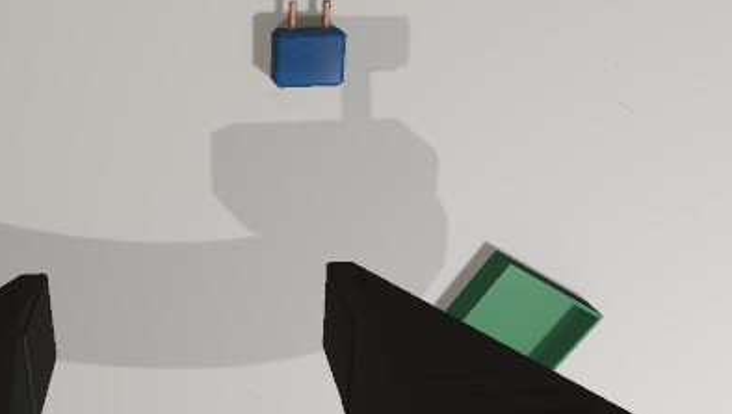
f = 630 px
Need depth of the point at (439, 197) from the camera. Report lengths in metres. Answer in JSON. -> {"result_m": 0.433}
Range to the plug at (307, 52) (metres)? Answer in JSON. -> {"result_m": 0.343}
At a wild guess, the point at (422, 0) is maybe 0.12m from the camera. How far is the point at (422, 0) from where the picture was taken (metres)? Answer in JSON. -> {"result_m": 0.37}
